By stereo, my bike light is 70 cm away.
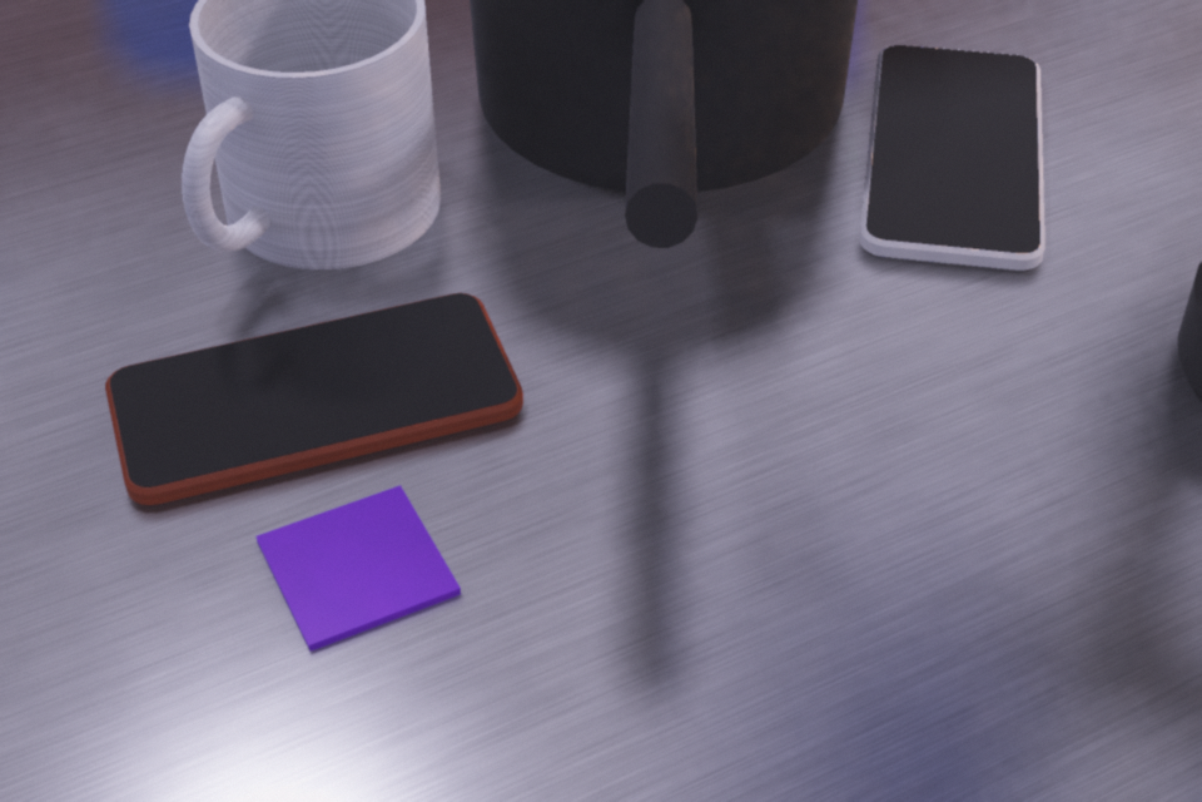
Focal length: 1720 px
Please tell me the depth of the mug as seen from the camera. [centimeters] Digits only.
64

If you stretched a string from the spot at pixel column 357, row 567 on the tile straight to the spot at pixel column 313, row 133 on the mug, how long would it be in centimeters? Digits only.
17.3

